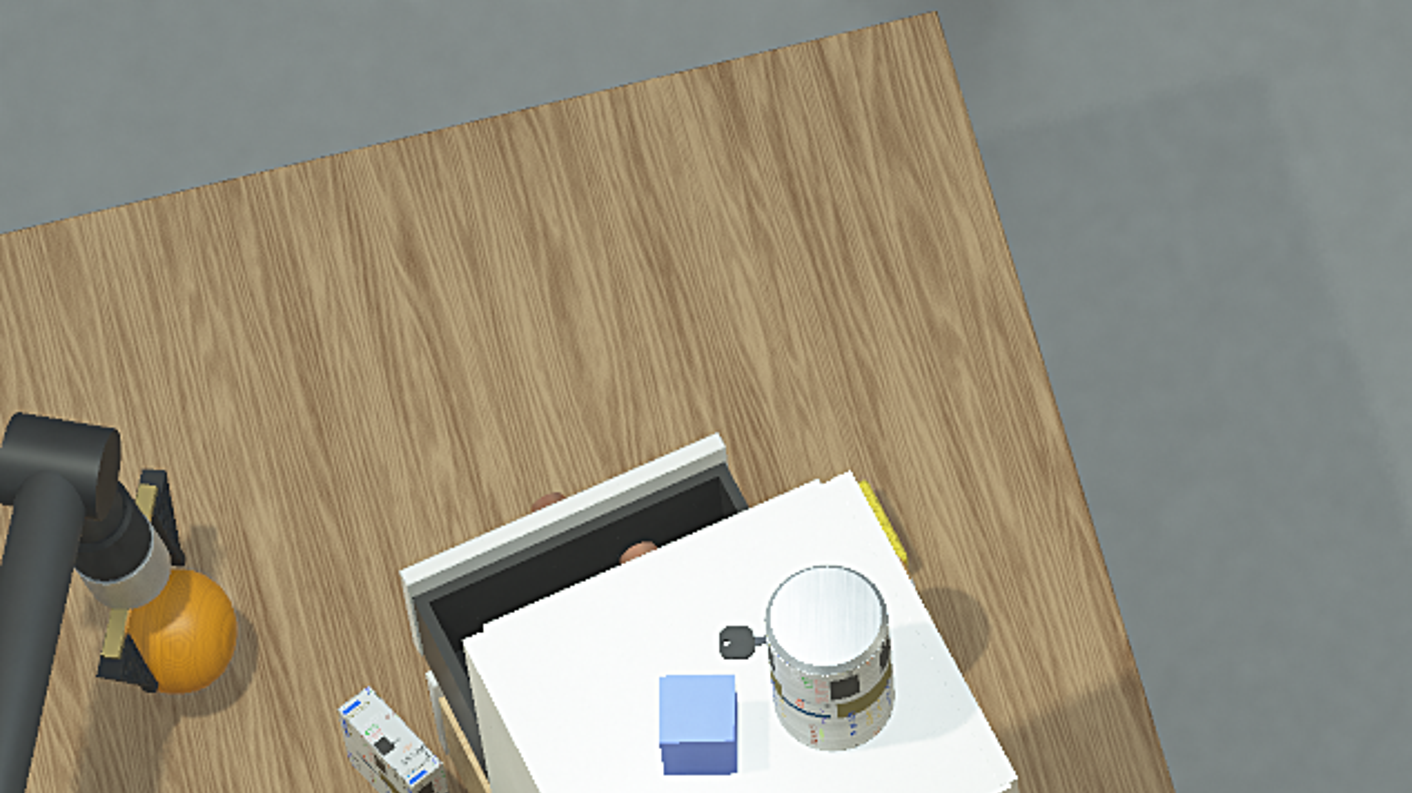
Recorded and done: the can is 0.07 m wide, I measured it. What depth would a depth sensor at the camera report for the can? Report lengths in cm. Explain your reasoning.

Real span = 7.0 cm (as stated)
Opposite edges: (770, 663), (890, 652)
Span in the image = √((890 - 770)² + (663 - 652)²) = 121 px
Focal length ≈ 8200 px
Distance = focal length · real span / span in the image = 8200 · 7.0 / 121 = 474.4 cm
